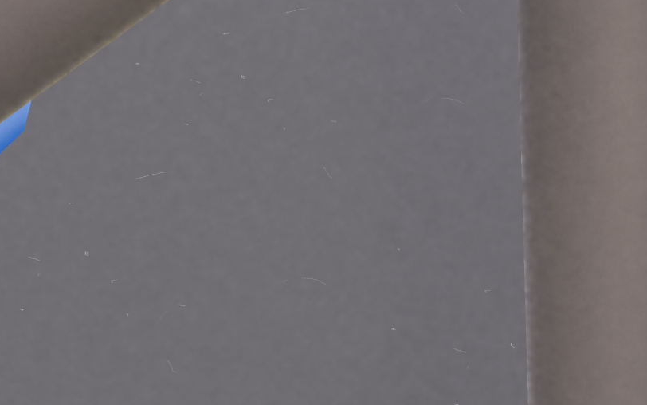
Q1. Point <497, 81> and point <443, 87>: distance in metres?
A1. 0.05 metres

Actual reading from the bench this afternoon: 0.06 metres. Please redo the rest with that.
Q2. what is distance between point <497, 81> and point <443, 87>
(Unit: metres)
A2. 0.06 metres

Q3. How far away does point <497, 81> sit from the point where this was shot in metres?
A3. 4.46 metres

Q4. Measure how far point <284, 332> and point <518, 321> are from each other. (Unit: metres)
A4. 0.22 metres

